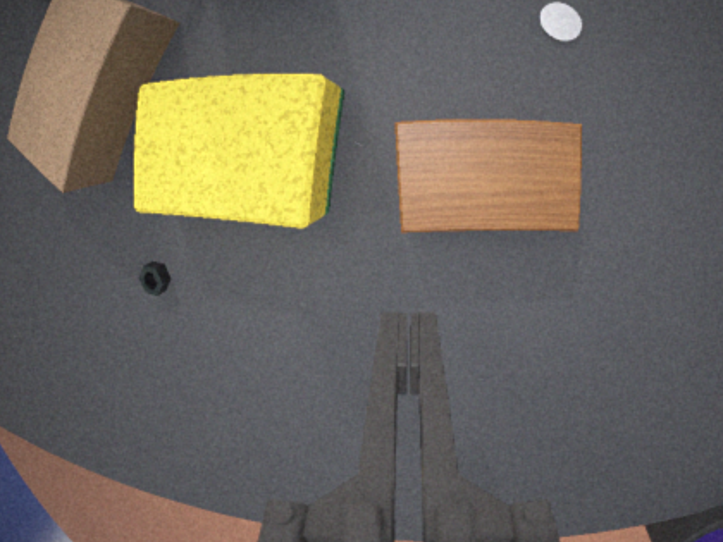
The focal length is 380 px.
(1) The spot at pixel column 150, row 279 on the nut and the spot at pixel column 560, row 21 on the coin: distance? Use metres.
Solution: ~0.237 m
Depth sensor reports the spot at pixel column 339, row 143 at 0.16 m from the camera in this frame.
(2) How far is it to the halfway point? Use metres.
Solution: 0.08 m
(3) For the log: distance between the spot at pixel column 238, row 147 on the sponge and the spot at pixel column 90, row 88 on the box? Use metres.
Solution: ~0.089 m
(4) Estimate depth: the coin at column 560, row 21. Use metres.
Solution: ~0.122 m
